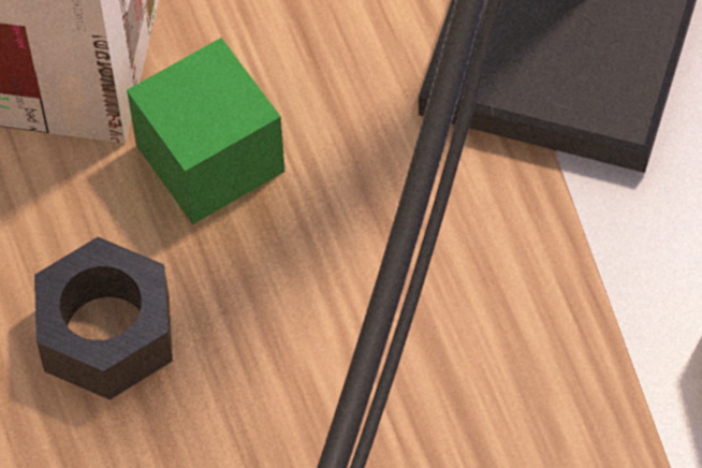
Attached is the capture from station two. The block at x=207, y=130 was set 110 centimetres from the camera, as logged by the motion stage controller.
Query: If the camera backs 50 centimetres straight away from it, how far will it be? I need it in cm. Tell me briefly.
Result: That comes to 160 centimetres.
